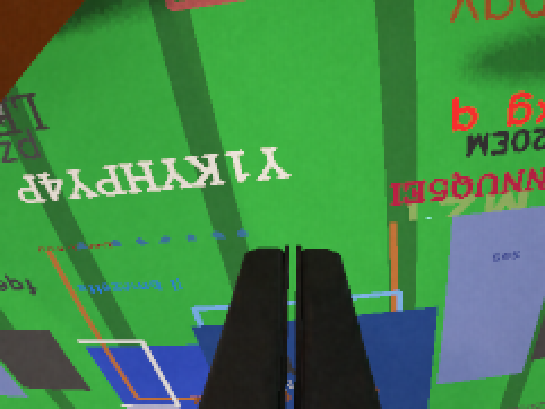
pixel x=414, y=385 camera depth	204 mm
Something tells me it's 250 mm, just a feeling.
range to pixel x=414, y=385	204 mm
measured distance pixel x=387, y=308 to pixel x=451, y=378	52 mm
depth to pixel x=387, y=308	174 mm
